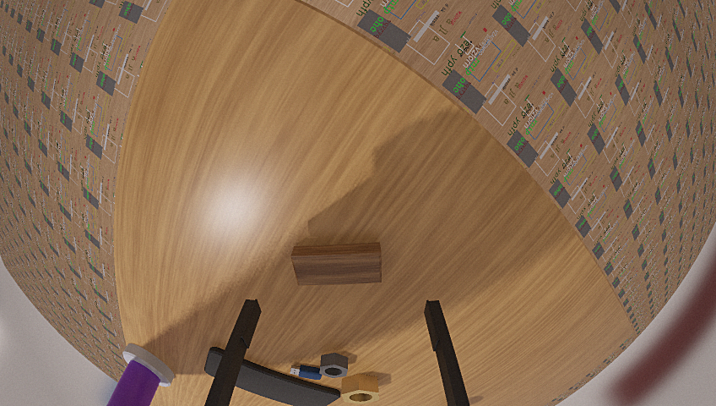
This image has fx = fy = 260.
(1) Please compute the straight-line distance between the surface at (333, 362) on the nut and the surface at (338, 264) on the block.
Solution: About 11.9 cm
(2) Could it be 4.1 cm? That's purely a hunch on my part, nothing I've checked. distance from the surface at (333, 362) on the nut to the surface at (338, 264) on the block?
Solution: About 11.9 cm
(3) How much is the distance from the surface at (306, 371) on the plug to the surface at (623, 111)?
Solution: About 141.4 cm
